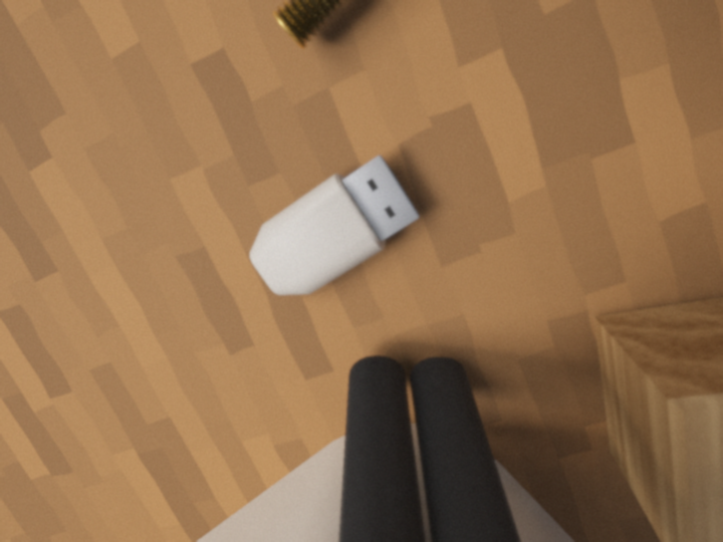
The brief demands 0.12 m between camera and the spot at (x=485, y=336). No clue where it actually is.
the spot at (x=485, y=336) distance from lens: 0.1 m
